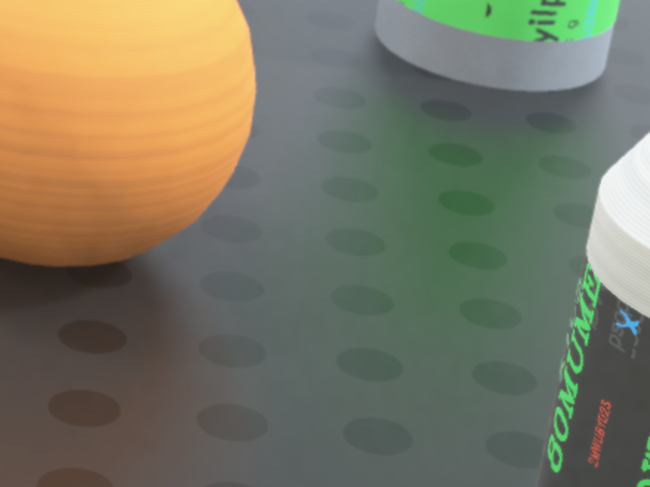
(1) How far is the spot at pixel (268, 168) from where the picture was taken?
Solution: ~55.6 cm
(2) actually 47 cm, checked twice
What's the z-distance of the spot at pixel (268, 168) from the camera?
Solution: 47 cm
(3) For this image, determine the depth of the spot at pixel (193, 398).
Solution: ~38.1 cm
